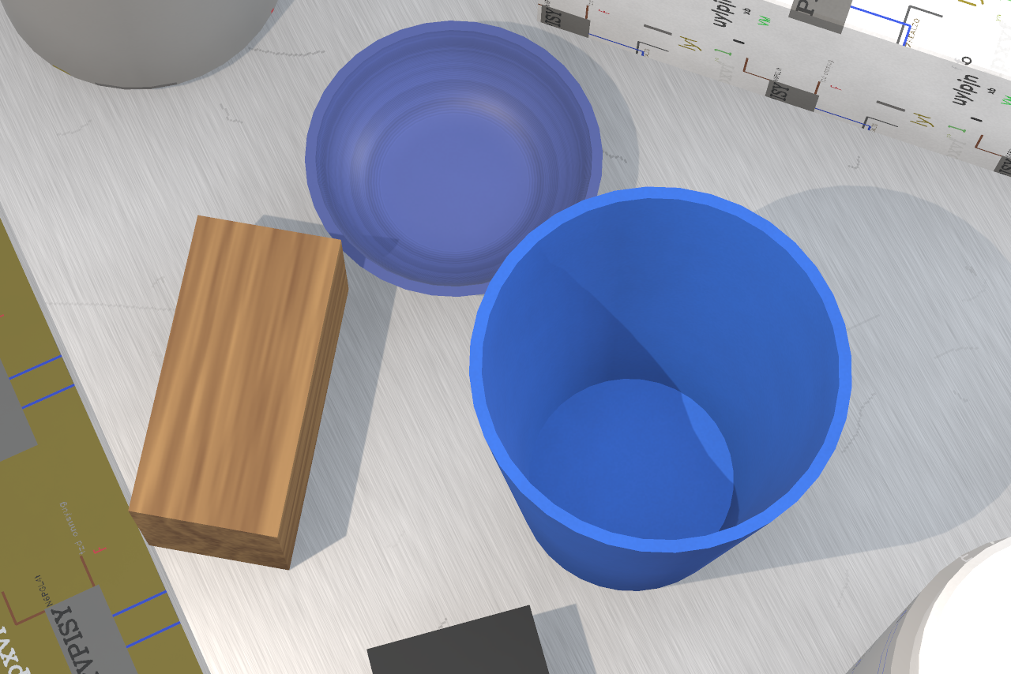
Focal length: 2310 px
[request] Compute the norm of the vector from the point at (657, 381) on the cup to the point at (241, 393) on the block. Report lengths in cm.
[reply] 12 cm
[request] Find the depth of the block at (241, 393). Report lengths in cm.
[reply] 61.2 cm
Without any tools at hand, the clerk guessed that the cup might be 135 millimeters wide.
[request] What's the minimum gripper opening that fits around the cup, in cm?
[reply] 9 cm
